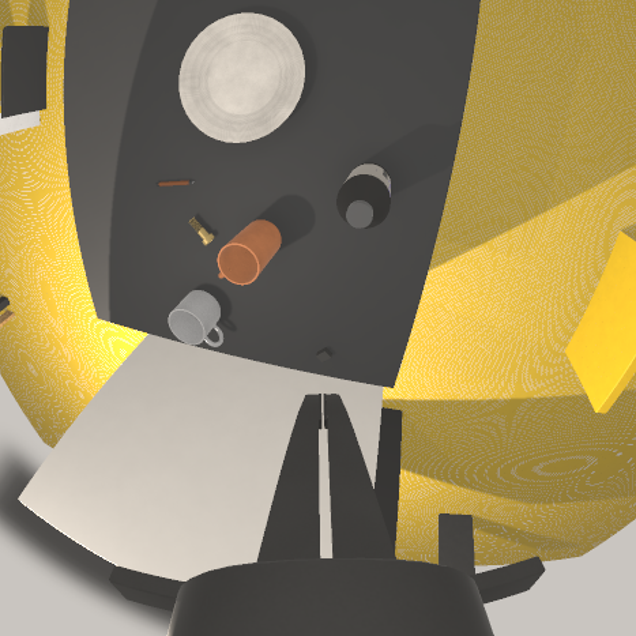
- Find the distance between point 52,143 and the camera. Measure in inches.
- about 58.1 inches
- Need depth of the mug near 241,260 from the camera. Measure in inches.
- about 23.3 inches
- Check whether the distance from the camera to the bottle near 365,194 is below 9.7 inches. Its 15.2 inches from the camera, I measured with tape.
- no
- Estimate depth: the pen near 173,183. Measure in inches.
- about 22.8 inches
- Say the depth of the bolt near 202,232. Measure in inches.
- about 24.2 inches
